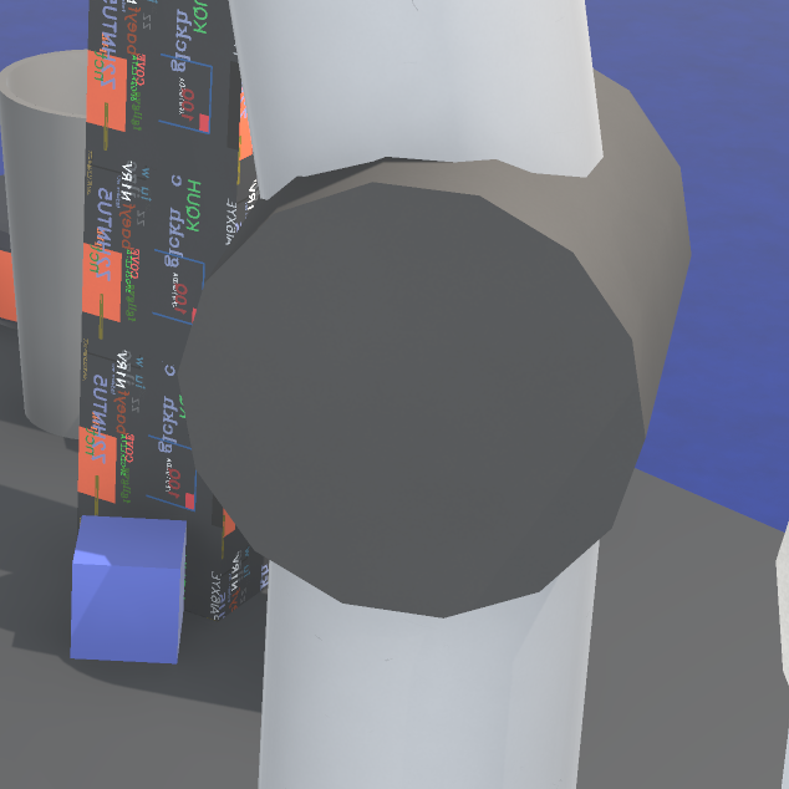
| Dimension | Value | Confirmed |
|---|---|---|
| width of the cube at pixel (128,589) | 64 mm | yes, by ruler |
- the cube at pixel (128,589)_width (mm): 64
